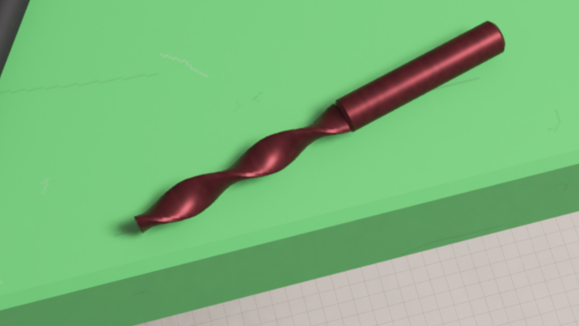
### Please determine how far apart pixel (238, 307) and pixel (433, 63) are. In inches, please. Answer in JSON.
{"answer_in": 32.9}

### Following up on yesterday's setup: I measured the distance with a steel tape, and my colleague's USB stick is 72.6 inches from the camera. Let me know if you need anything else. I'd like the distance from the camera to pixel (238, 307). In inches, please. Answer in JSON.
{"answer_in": 42}

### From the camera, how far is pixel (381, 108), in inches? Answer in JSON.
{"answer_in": 9.5}

